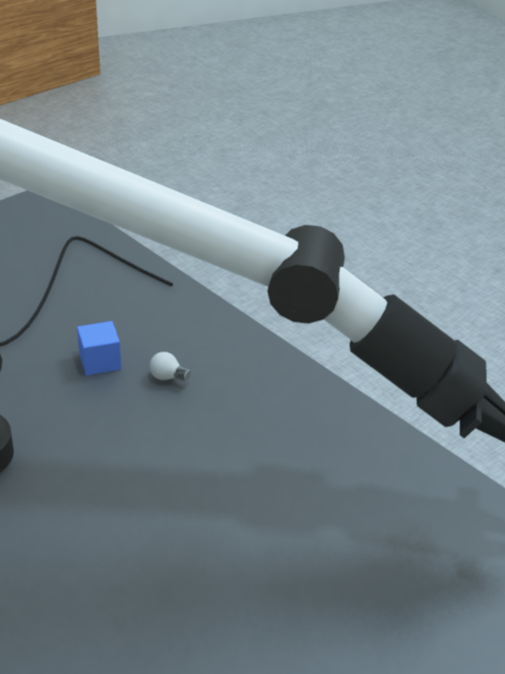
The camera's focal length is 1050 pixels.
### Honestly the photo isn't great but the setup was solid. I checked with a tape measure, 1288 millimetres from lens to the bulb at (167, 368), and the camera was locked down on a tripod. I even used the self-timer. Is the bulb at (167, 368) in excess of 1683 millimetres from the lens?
No.

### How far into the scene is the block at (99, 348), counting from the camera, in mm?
1293 millimetres.

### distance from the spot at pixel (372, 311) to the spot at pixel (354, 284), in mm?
31 millimetres.

